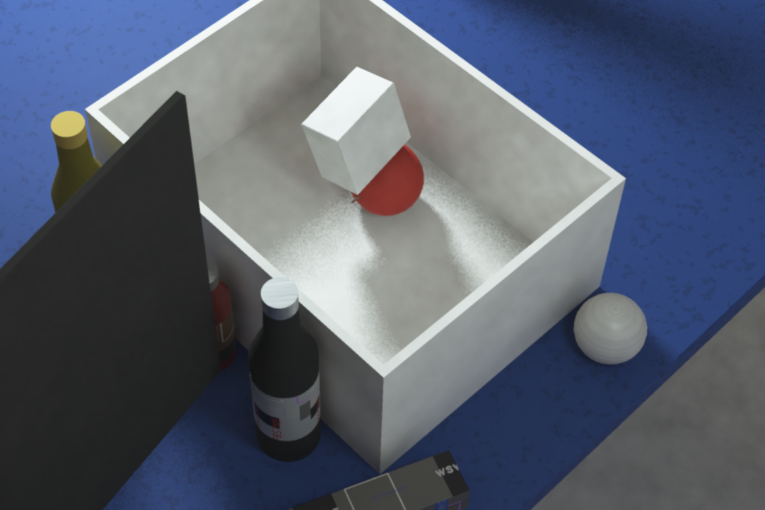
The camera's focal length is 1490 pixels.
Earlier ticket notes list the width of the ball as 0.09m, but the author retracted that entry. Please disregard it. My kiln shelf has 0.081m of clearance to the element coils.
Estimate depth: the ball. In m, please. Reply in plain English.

The scene depth at the ball is 1.36 m.

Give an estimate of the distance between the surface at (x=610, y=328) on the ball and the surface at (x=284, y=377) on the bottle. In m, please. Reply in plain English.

The segment joining the surface at (x=610, y=328) on the ball and the surface at (x=284, y=377) on the bottle has a length of 0.32 m.

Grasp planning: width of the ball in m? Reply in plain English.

The span of the ball from edge to edge is 0.06 m.

